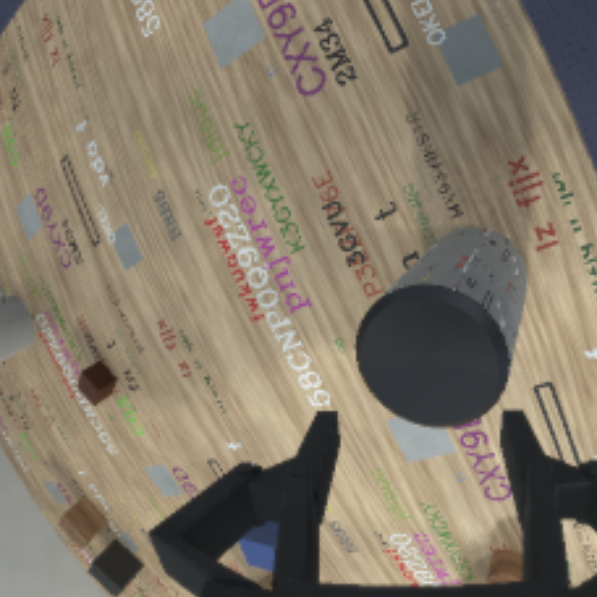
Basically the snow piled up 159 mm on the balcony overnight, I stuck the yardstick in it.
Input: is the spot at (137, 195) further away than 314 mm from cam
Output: Yes.
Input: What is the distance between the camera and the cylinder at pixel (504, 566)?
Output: 339 mm, roughly.
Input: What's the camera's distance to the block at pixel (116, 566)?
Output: It's roughly 635 mm from the lens.
